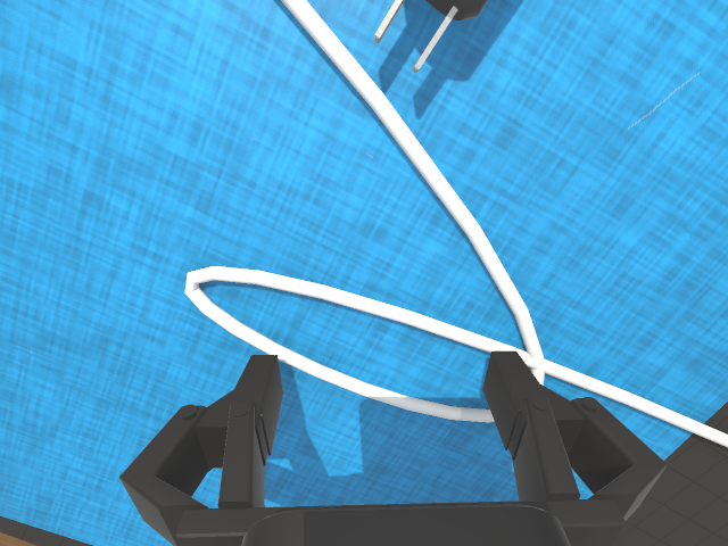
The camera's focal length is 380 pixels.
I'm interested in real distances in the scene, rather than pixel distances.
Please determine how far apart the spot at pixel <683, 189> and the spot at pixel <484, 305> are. 2.9 inches
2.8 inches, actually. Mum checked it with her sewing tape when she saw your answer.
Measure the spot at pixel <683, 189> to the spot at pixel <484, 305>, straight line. 2.8 inches
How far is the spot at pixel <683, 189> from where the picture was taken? 4.7 inches
